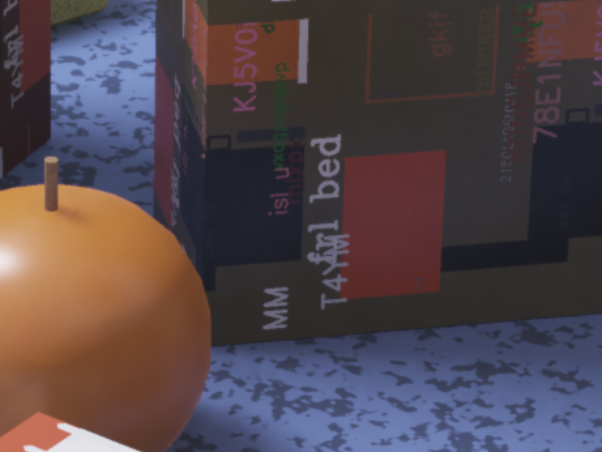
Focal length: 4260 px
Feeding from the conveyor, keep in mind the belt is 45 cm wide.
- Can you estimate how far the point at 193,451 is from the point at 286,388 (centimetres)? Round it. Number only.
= 3
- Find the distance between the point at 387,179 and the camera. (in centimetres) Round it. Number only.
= 84
